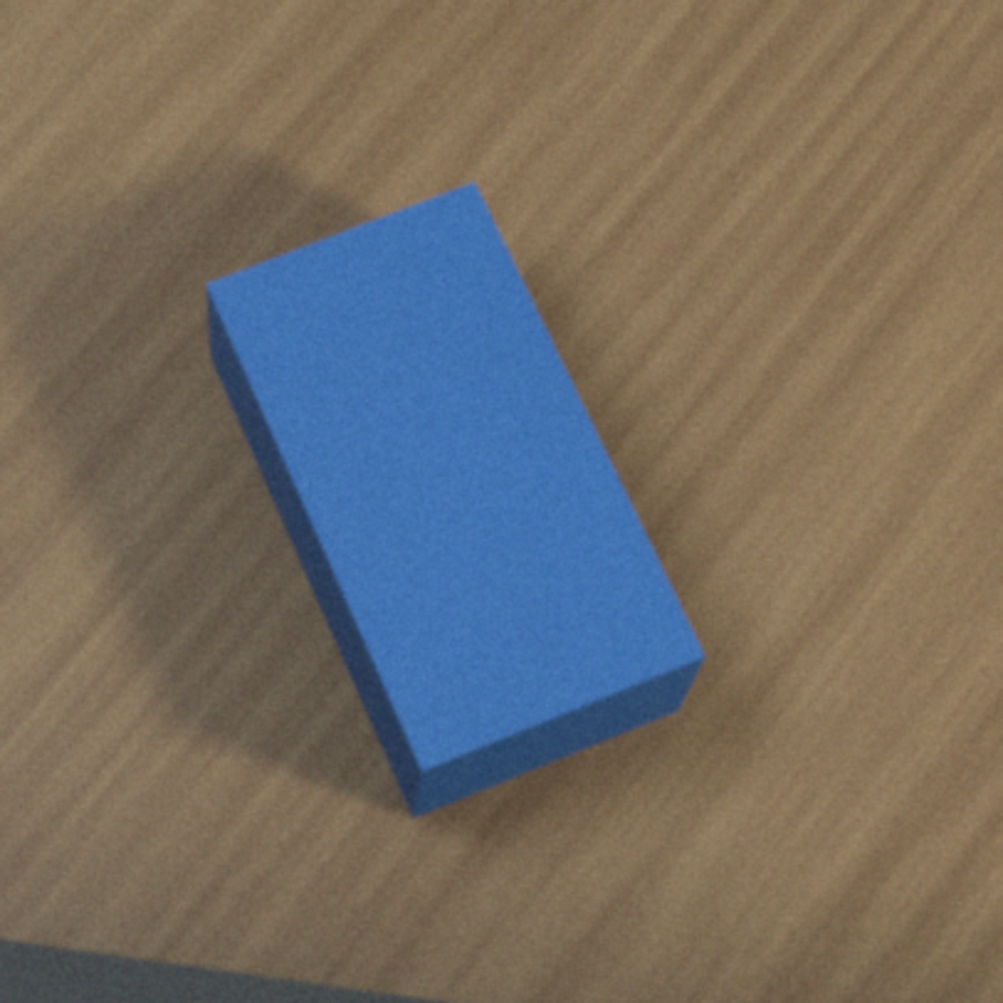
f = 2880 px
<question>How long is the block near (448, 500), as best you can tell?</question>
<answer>~2.8 inches.</answer>
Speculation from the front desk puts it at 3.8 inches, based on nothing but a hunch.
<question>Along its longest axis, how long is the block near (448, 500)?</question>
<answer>~2.8 inches.</answer>
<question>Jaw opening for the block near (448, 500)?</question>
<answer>~1.6 inches.</answer>
